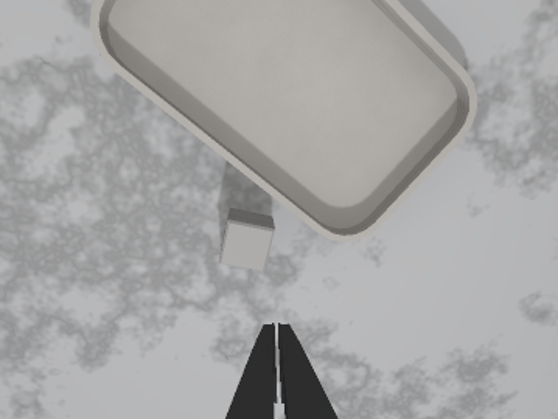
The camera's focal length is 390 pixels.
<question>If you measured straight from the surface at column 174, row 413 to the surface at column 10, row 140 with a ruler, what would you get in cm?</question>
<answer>19 cm.</answer>
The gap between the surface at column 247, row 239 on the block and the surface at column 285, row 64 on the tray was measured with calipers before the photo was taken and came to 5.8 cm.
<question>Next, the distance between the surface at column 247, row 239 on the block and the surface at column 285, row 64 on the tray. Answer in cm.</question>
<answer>5.8 cm.</answer>
